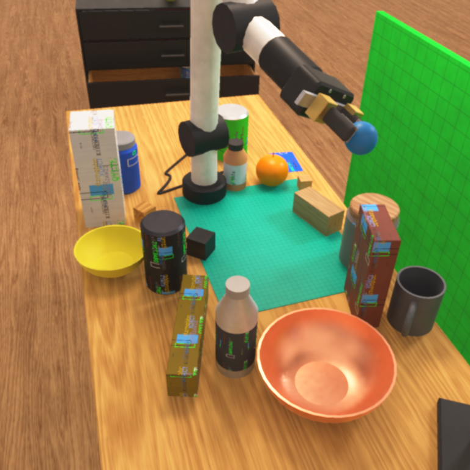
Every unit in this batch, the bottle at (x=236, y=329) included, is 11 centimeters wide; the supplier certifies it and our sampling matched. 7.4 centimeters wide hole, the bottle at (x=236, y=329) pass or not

Nope

